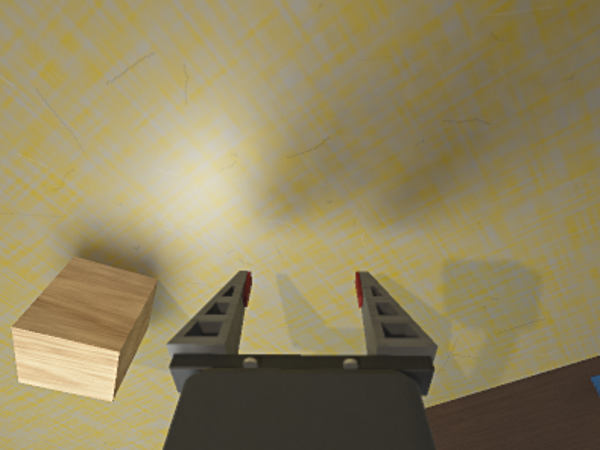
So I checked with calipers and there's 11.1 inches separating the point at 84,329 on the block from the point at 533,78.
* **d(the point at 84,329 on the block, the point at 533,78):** 11.1 inches.
